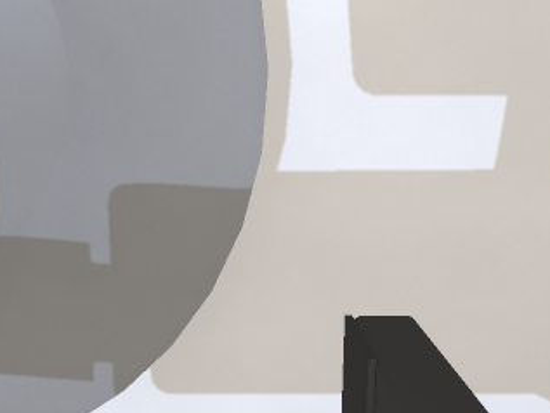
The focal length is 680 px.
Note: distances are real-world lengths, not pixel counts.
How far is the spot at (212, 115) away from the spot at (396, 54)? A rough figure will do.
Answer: 4 centimetres.
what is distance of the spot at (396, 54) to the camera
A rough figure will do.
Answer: 15 centimetres.
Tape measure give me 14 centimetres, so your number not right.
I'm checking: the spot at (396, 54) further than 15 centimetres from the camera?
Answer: No.
